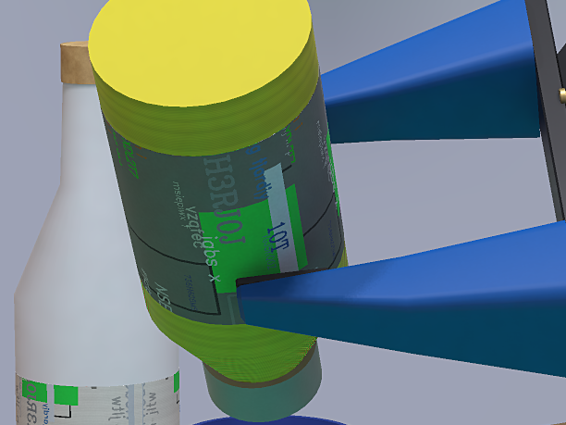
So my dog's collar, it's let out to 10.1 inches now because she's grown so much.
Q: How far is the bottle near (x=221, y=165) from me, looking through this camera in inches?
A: 23 inches
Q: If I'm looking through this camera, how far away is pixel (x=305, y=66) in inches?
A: 23 inches
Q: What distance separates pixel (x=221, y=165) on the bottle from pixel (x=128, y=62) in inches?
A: 1.2 inches
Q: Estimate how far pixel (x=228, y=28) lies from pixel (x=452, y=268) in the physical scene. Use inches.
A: 3 inches
